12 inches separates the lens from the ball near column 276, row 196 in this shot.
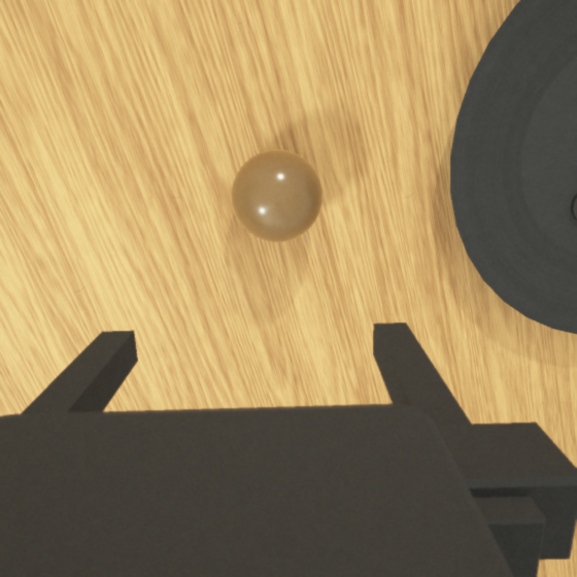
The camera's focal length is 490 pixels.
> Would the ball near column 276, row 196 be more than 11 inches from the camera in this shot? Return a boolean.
True
